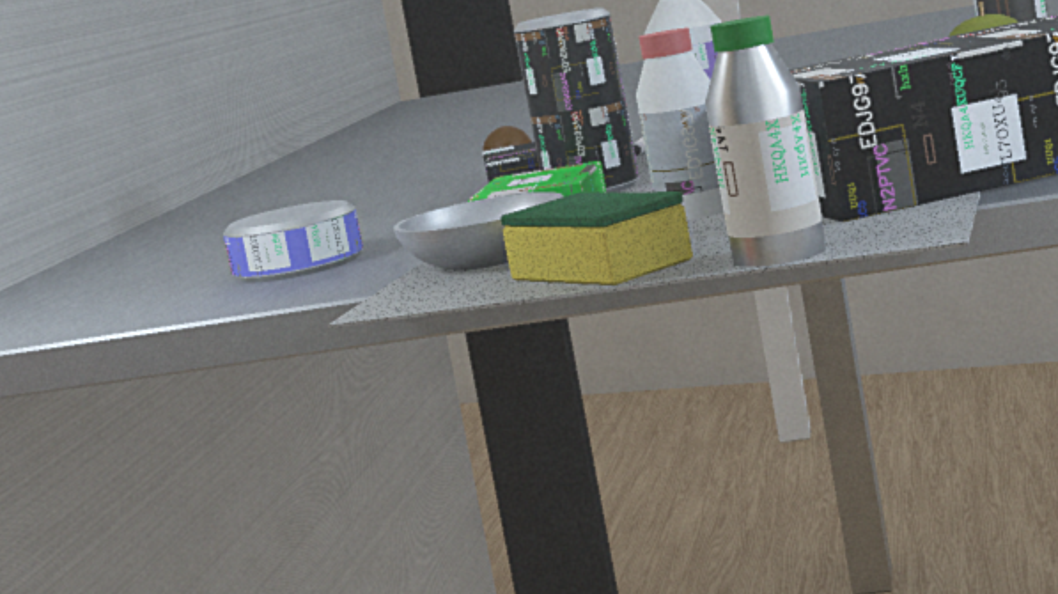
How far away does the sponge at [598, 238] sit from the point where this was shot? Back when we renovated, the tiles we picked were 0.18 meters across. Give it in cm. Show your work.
Real size ≈ 10.0 cm
Edge pixels: (505, 245), (688, 233)
Size in pixels = √((688 − 505)² + (245 − 233)²) = 183 px
Focal length ≈ 1960 px
Depth = focal length × real size / size in pixels = 1960 × 10.0 / 183 = 107.1 cm
